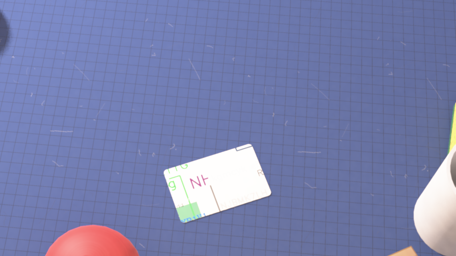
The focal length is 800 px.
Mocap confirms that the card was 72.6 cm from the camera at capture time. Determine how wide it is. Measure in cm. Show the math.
Depth ≈ 72.6 cm, as given
Opposite edges: (208, 156), (226, 209)
Size in the image = √((226 − 208)² + (209 − 156)²) = 56 px
Actual size = depth × size in the image ÷ focal length = 72.6 × 56 ÷ 800 = 5.1 cm
